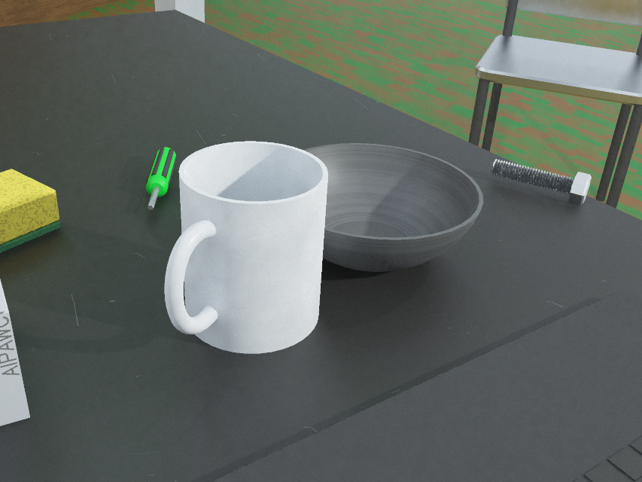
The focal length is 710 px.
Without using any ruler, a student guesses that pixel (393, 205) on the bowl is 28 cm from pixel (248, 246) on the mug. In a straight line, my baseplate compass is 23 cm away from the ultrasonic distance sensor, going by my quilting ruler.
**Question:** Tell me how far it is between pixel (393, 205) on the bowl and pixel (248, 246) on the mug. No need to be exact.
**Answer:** 22 cm

